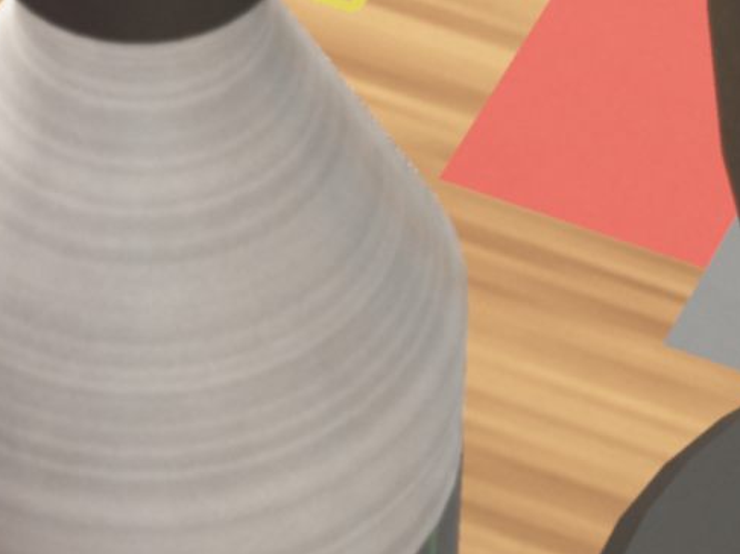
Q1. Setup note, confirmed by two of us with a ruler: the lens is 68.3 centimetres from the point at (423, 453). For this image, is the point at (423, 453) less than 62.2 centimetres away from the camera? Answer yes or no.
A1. no

